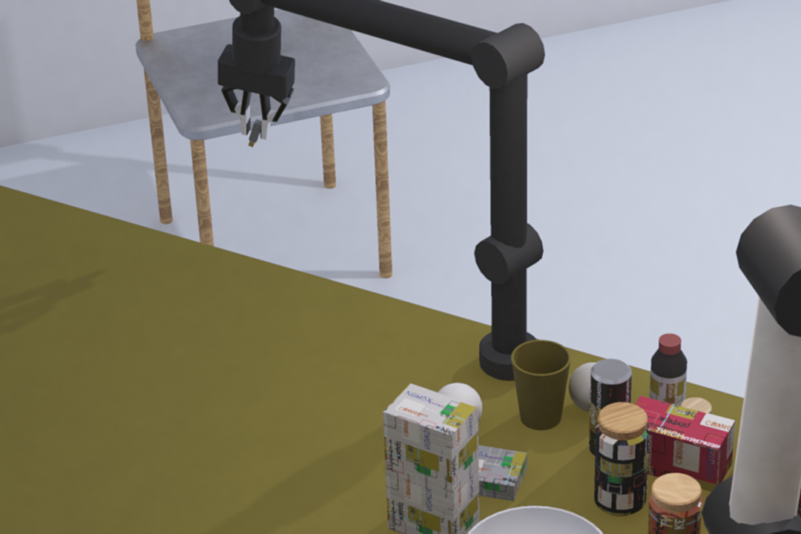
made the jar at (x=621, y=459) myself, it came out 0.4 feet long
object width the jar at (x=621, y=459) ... 0.2 feet
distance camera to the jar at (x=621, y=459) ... 7.7 feet
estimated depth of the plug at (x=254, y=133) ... 9.2 feet
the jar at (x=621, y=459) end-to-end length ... 0.4 feet
